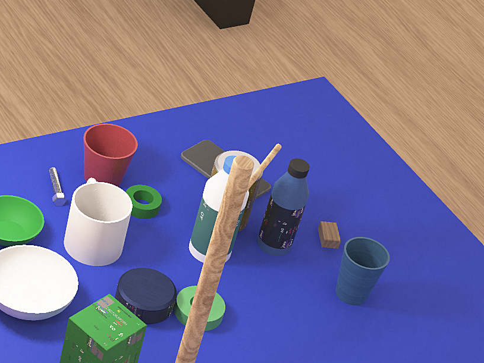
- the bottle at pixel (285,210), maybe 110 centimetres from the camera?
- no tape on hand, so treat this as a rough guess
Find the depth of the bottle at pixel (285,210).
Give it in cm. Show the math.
Real size ≈ 5.2 cm
Edge pixels: (269, 201), (302, 212)
Apparent size = √((302 - 269)² + (212 - 201)²) = 35 px
Focal length ≈ 1460 px
Distance from the camera = focal length × real size / apparent size = 1460 × 5.2 / 35 = 216.9 cm
